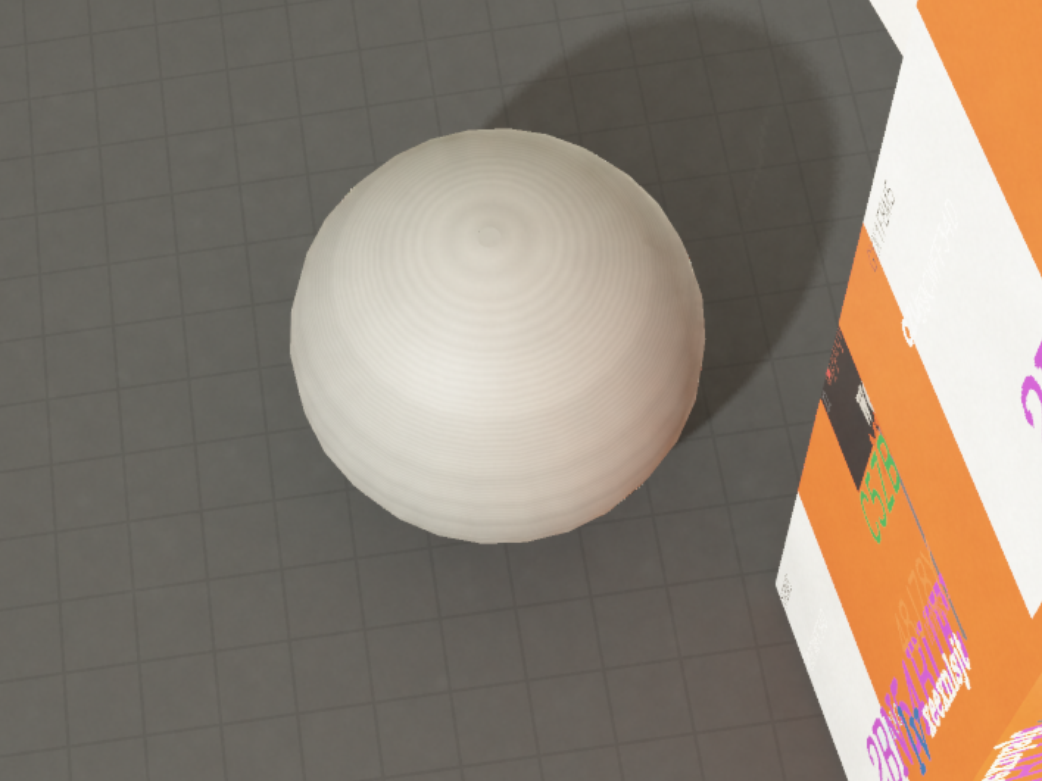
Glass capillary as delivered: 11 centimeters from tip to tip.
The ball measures 5 centimeters across.
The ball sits 27 centimeters from the camera.
